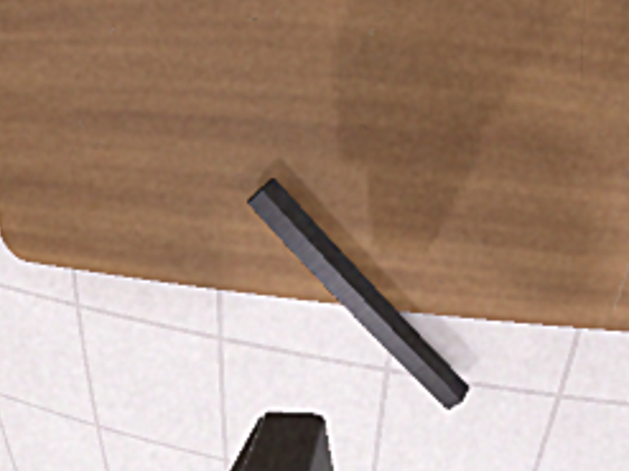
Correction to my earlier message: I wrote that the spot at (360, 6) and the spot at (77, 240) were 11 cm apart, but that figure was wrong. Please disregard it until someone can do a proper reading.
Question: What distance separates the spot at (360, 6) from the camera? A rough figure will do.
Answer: 12 cm

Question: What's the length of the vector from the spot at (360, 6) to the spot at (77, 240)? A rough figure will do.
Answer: 9 cm

